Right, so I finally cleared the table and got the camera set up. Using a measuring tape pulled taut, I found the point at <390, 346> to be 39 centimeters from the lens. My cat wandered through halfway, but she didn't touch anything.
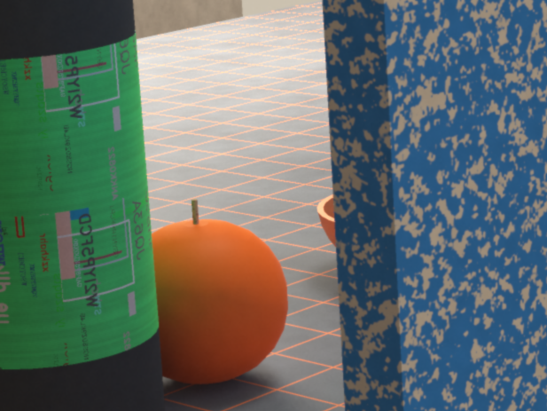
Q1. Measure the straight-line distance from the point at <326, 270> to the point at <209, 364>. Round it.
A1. about 15 centimeters

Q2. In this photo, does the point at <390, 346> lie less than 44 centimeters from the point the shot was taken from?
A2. yes

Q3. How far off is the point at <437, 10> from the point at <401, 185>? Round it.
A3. about 3 centimeters

